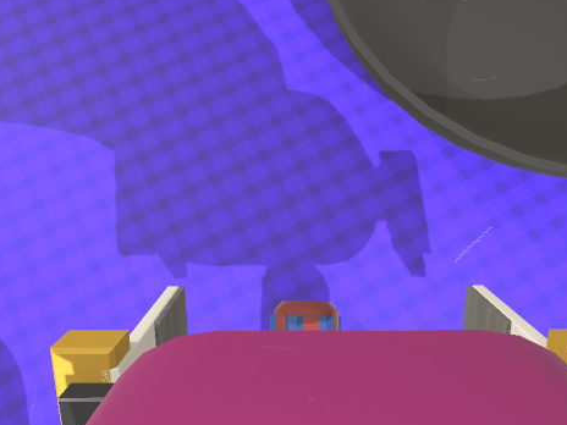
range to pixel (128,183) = 0.185 m
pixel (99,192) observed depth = 0.184 m
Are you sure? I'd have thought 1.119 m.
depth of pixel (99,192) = 0.184 m
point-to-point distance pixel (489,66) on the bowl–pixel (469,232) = 0.078 m
